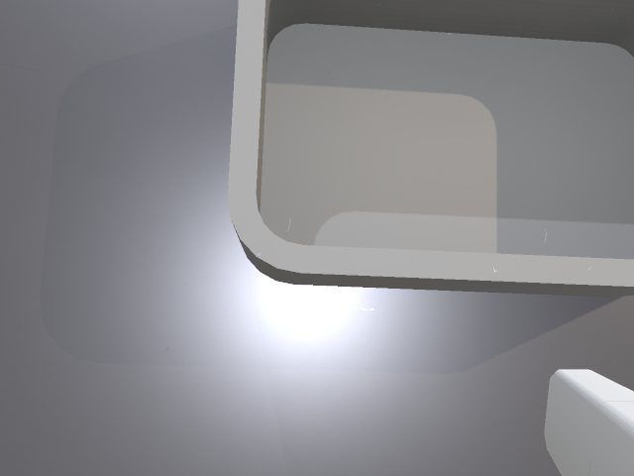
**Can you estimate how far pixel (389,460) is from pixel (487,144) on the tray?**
10.9 cm

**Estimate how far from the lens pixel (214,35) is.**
21.9 cm

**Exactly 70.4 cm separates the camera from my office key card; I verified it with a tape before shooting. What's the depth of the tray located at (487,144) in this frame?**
21.7 cm

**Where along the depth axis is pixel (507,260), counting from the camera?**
16.5 cm

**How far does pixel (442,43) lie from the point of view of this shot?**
22.1 cm

